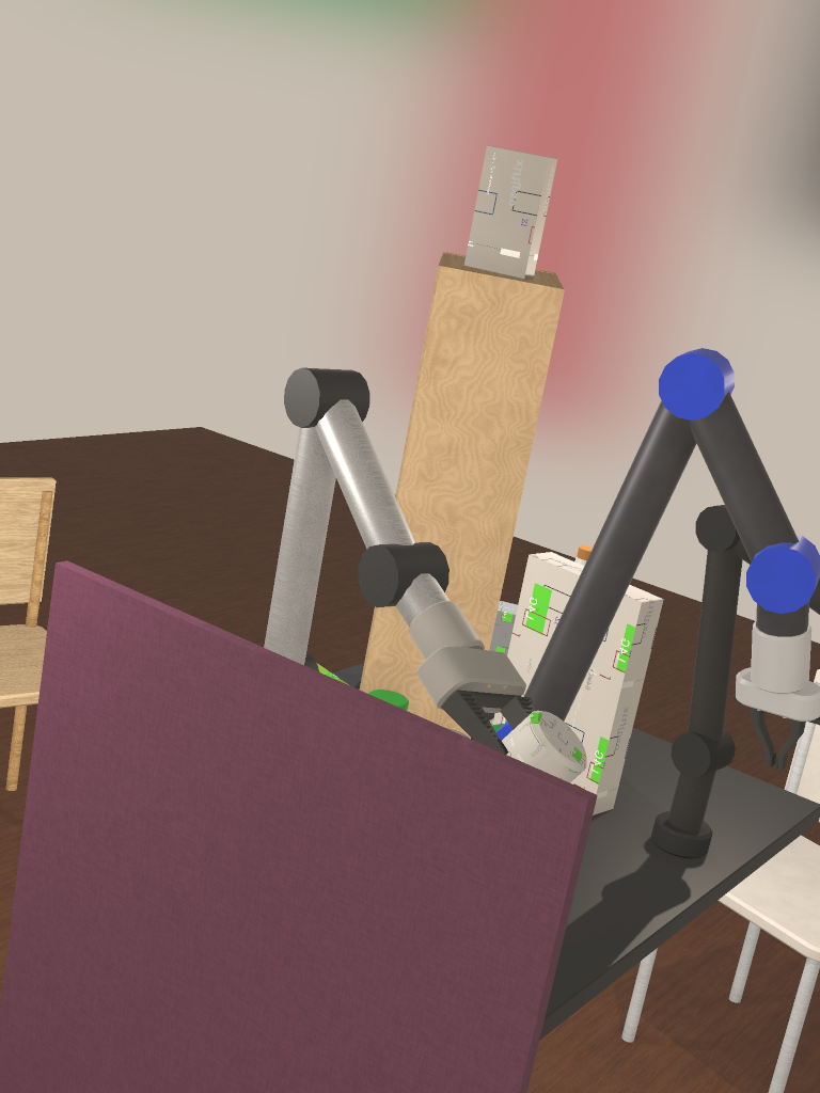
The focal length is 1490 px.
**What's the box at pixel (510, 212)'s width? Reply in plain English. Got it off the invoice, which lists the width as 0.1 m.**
0.1 m wide.

